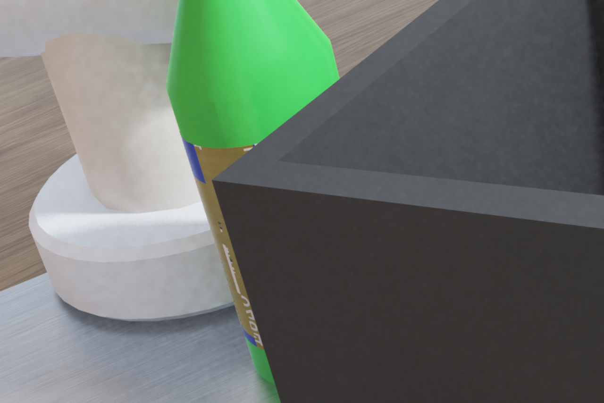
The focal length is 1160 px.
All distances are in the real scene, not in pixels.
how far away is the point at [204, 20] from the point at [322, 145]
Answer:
76 millimeters
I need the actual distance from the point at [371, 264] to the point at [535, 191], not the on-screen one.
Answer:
43 millimeters
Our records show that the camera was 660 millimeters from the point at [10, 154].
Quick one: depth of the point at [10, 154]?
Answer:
660 millimeters
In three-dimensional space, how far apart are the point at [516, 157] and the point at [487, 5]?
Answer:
54 millimeters
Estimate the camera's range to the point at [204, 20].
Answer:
346 millimeters
